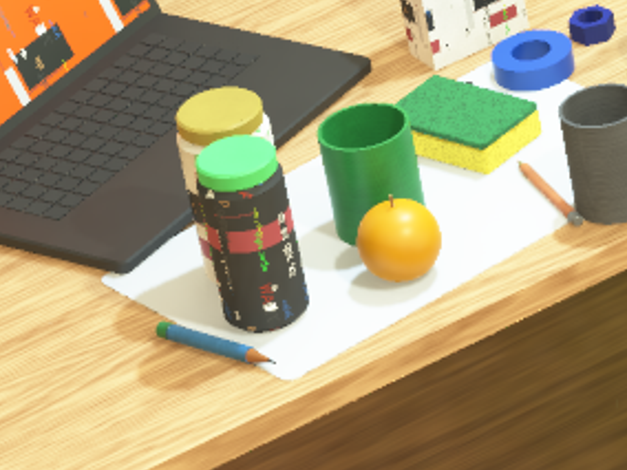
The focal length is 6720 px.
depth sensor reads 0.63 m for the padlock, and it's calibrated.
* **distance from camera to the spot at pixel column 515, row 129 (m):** 5.21
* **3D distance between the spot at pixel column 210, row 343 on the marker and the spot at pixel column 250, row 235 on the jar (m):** 0.09
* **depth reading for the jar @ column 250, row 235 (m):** 5
